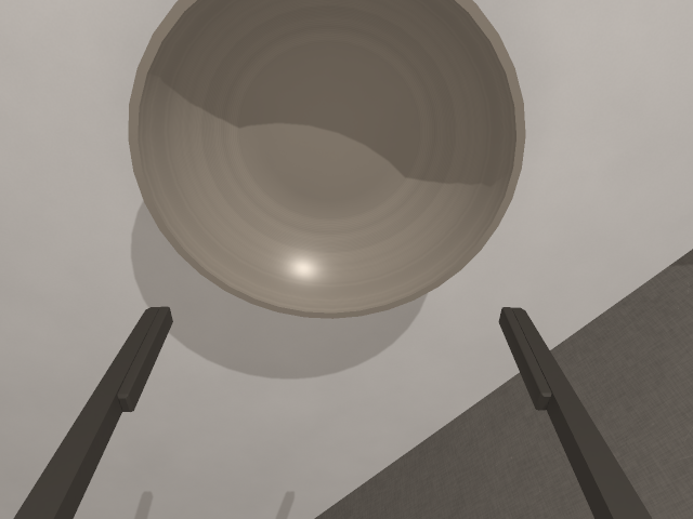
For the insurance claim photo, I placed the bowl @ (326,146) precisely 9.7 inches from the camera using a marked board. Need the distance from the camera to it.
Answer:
It's 9.7 inches away.
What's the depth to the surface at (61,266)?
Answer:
It's 11.3 inches away.
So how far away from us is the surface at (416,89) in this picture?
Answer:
Depth: 9.1 inches.
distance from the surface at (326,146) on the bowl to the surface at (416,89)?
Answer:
Straight line: 2 inches.
